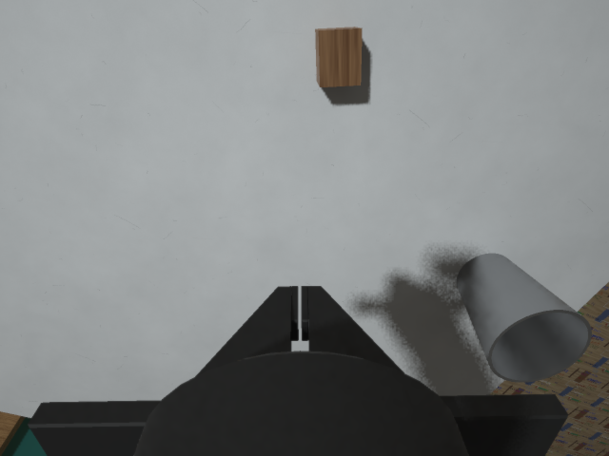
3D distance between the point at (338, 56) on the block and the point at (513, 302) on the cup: 25.1 centimeters
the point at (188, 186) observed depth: 35.2 centimeters
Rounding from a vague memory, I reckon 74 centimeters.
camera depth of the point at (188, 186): 35.2 centimeters
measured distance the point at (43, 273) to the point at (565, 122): 52.2 centimeters
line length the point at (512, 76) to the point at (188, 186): 29.6 centimeters
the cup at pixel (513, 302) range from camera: 33 centimeters
